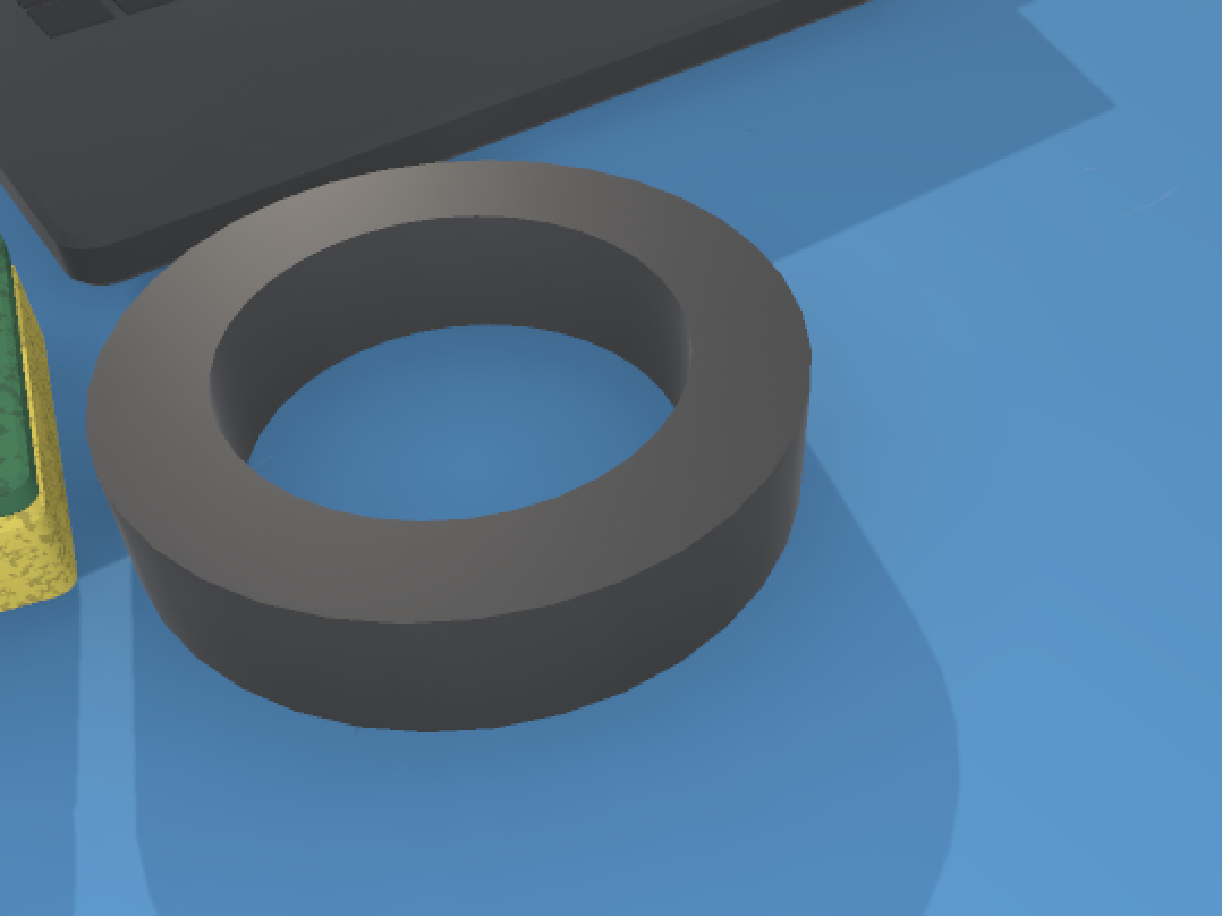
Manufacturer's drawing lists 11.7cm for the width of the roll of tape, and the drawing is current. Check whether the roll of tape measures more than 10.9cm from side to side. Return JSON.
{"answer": true}
